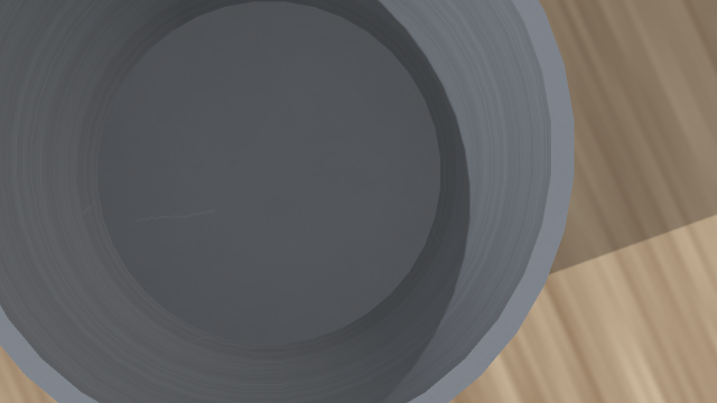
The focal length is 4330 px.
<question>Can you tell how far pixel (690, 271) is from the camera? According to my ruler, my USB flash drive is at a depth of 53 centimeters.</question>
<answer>67 centimeters</answer>
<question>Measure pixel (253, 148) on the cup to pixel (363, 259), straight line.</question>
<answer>2.4 centimeters</answer>
